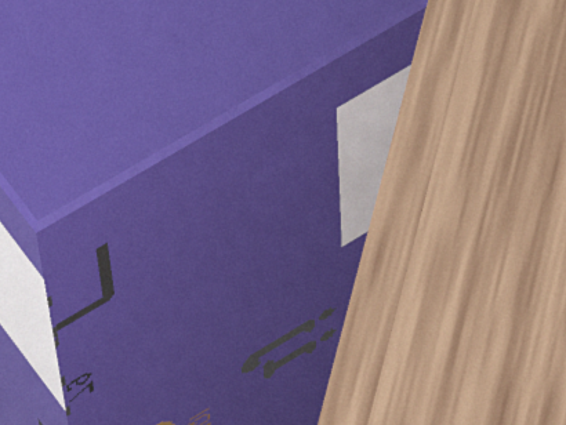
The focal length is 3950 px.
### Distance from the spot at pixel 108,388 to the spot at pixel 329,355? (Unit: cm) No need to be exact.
4 cm

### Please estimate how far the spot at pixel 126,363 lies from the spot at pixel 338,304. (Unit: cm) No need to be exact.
4 cm

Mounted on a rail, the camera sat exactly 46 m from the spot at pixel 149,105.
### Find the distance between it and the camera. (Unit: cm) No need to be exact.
It looks closer to 46 cm, so I'd double-check that 46 m.

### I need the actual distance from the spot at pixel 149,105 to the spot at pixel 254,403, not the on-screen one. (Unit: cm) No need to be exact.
7 cm

